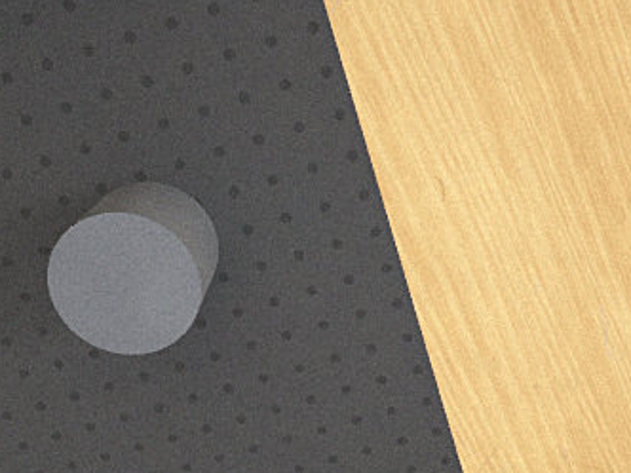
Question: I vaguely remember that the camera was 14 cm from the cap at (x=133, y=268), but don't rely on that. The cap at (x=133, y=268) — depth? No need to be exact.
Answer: The depth is 18 cm.

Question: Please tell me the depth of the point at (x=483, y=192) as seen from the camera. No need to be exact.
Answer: Around 21 cm.

